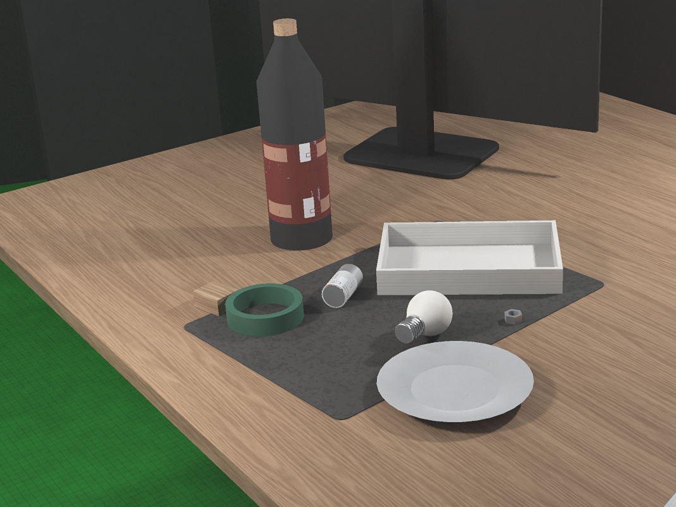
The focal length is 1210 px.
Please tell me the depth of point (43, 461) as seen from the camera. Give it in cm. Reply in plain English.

Roughly 250 cm from the viewpoint.

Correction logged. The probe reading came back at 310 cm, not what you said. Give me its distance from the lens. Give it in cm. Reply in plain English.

Depth: 310 cm.

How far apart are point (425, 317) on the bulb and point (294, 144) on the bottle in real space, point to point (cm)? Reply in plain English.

It comes to 43 cm.

